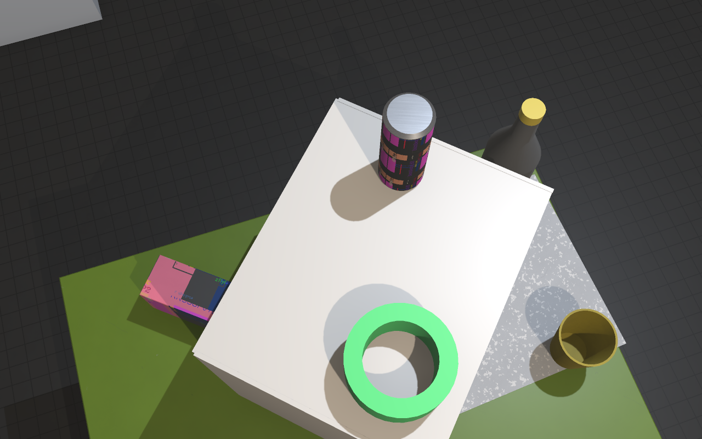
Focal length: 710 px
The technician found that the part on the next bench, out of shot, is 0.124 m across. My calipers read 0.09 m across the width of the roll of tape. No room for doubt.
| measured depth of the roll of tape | 0.574 m |
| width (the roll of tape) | 0.09 m |
